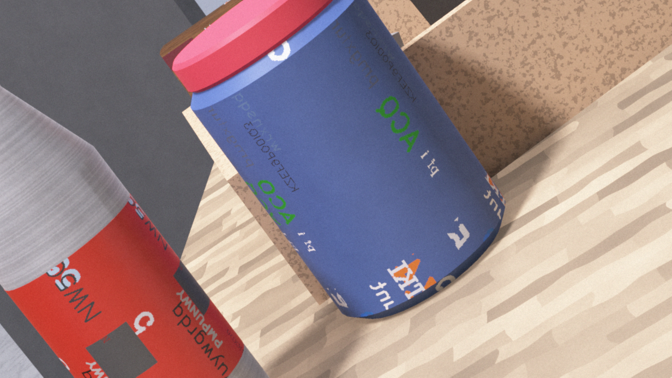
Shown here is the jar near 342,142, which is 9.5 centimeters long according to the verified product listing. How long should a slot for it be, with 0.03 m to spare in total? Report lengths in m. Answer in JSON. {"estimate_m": 0.125}
